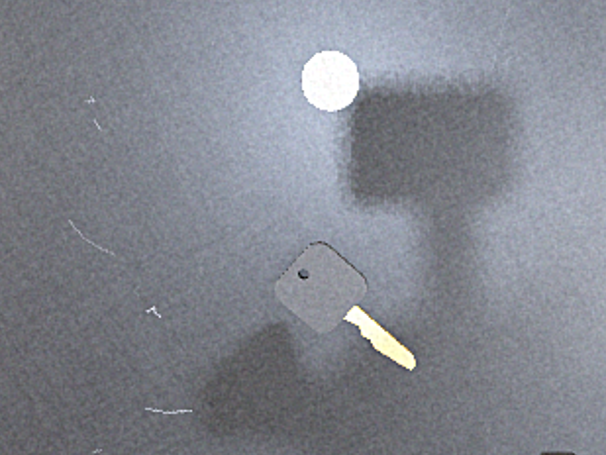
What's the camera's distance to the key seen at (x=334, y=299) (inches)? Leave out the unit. 8.5
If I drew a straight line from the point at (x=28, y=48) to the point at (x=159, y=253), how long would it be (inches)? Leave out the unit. 3.3
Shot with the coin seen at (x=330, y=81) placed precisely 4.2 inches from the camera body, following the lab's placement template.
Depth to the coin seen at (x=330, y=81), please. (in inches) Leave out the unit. 4.2
